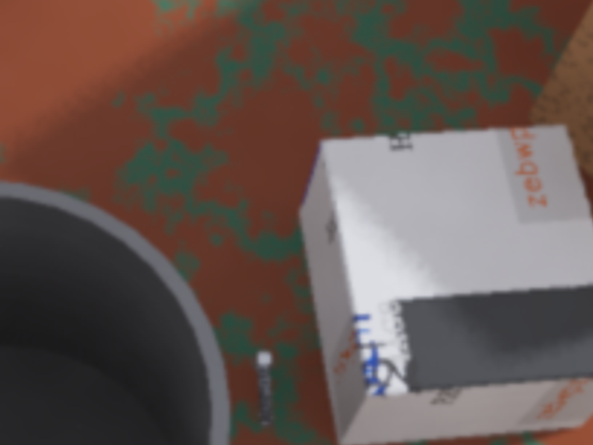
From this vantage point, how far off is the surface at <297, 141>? That's 33.4cm.
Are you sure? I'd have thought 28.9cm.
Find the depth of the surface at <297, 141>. Roughly 33.4cm from the viewpoint.
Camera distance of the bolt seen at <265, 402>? Roughly 29.5cm from the viewpoint.
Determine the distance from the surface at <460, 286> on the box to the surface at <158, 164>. Around 9cm.
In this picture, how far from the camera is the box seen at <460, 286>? Maybe 27.9cm.
